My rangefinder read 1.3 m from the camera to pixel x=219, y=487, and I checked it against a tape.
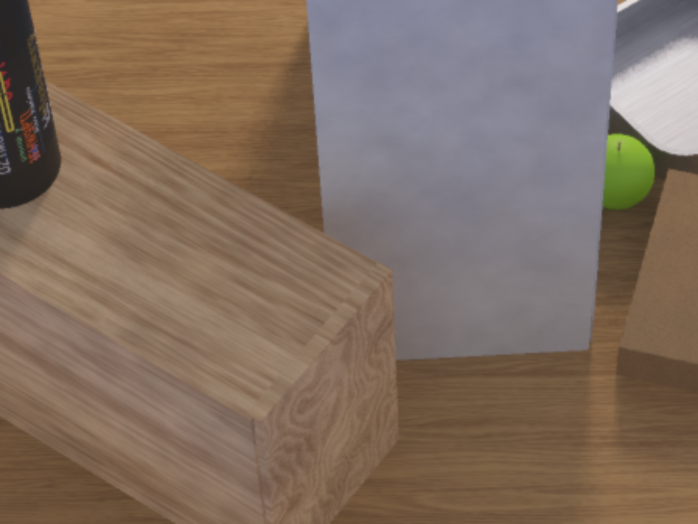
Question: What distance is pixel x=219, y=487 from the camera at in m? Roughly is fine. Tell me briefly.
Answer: Pixel x=219, y=487 sits 1.3 m from the camera.

